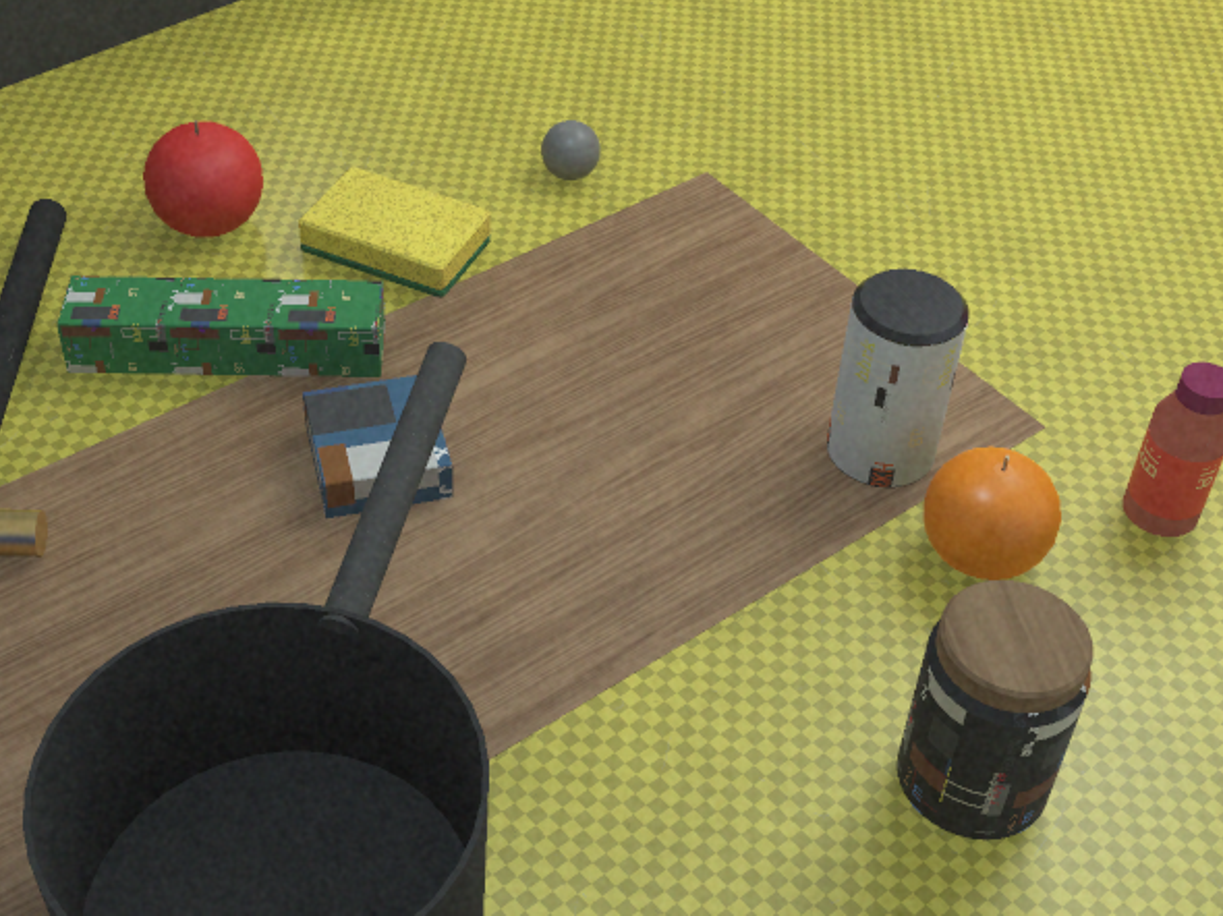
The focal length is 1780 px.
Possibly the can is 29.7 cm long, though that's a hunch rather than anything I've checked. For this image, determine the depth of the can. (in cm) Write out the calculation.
Real span ~ 13.1 cm
Endpoints: (871, 483), (918, 270)
Span in pixels = sqrt((918 - 871)**2 + (483 - 270)**2) = 218 px
Distance from the camera = focal length * real span / span in pixels = 1780 * 13.1 / 218 = 107.0 cm
